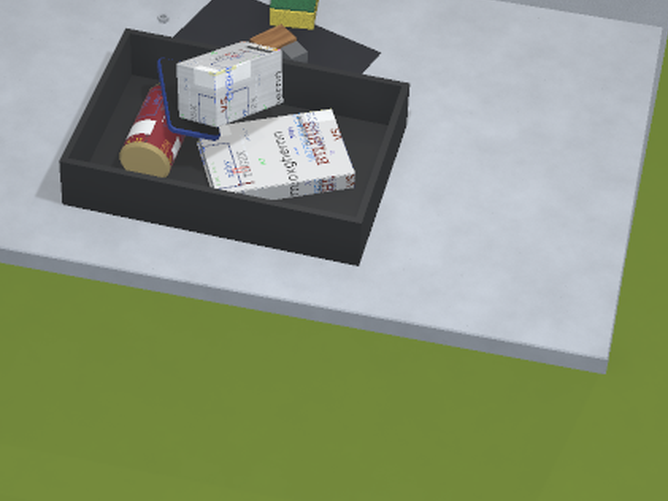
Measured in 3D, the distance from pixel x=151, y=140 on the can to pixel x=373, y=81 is 30 centimetres.
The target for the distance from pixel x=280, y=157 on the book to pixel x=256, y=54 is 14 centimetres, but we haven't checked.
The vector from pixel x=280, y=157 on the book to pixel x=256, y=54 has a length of 13 centimetres.
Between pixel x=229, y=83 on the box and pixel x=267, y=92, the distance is 7 centimetres.
